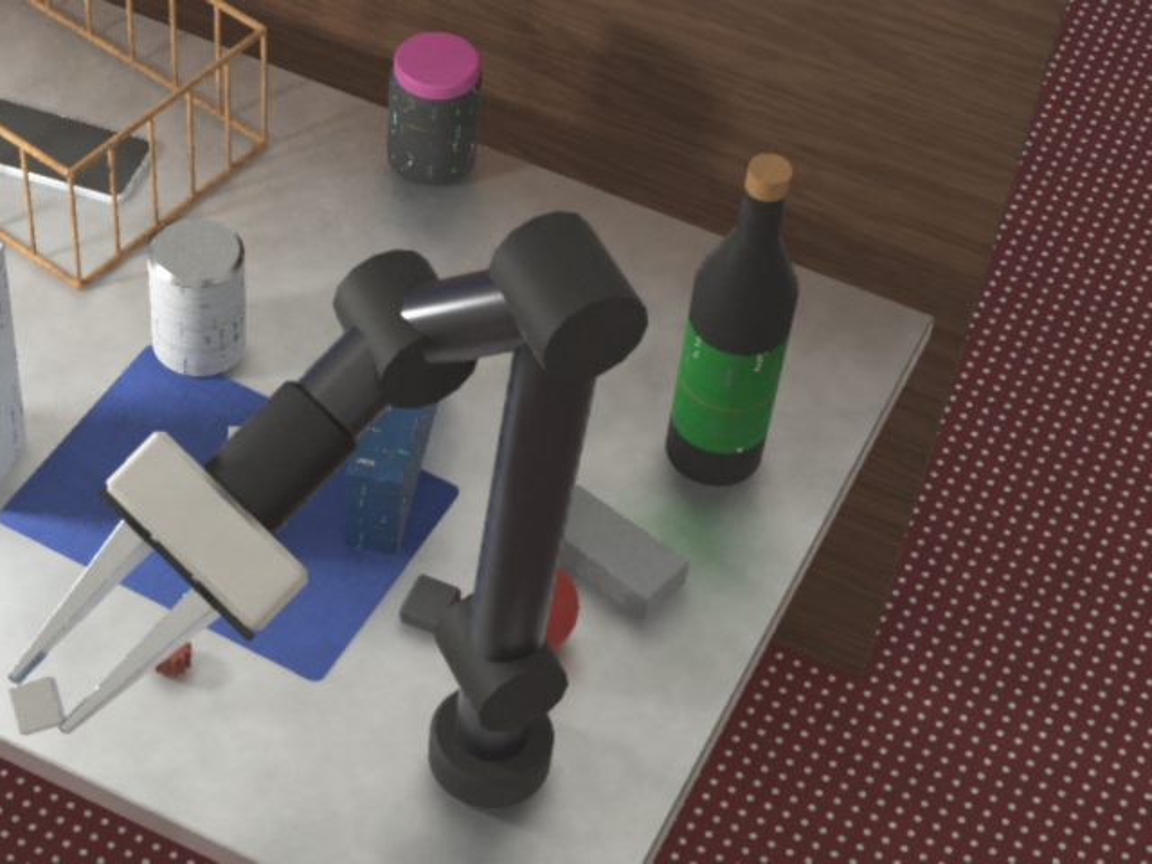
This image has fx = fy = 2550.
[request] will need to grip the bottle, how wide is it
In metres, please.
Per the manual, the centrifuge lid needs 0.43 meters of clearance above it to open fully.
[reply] 0.07 meters
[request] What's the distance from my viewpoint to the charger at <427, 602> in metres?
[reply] 1.86 meters
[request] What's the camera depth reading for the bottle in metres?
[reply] 1.84 meters
